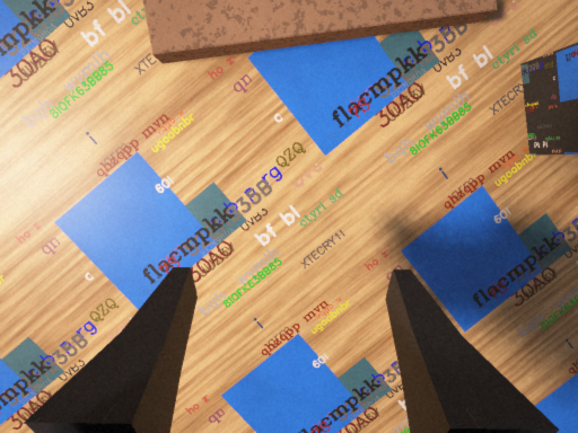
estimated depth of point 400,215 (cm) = 28
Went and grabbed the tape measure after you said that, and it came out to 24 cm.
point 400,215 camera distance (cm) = 24
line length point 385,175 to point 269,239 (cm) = 8
